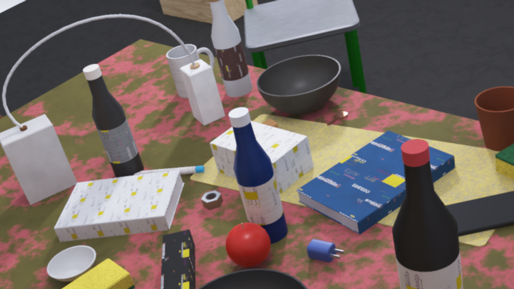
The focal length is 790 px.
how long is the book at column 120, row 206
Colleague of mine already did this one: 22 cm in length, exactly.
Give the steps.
Actual size ~ 22.0 cm (your figure)
No estimate is needed, so the answer is 22.0 cm.
